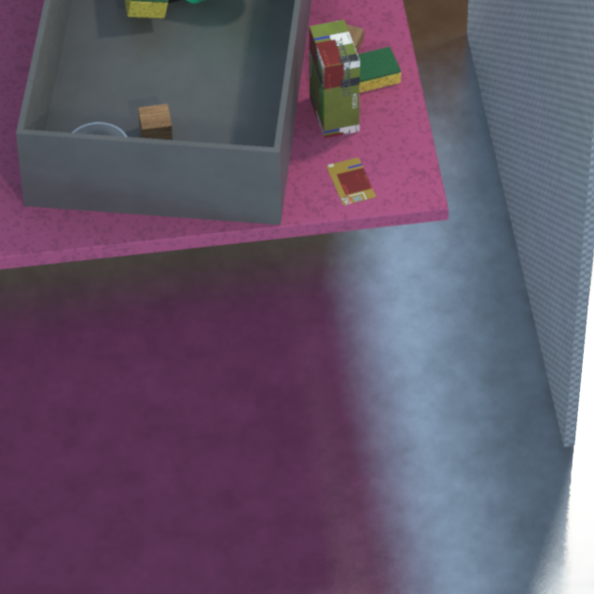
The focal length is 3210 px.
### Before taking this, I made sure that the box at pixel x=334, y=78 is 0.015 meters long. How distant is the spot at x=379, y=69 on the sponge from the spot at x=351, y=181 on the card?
About 0.22 meters

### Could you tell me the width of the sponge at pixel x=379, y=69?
About 0.06 meters

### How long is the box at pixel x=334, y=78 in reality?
That 0.015 meters doesn't fit this picture. I'd estimate 0.19 meters.

